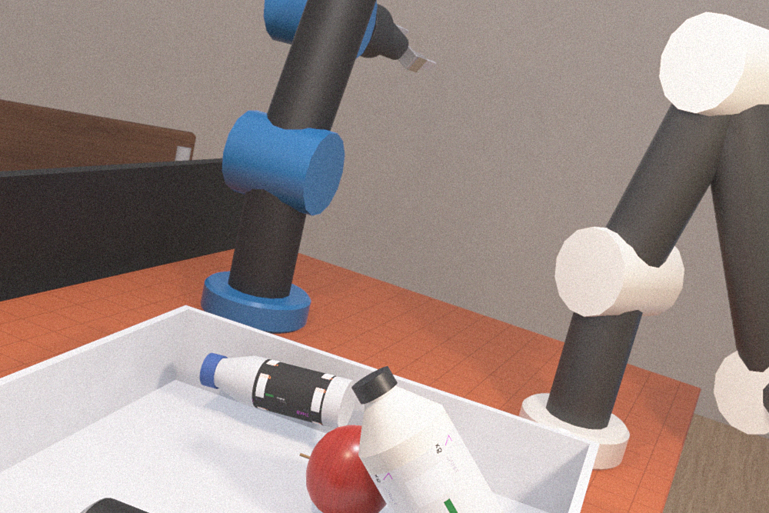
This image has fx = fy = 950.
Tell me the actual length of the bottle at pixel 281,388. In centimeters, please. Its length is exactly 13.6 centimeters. 13.6 centimeters
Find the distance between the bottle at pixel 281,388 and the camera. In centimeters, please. 78.8 centimeters
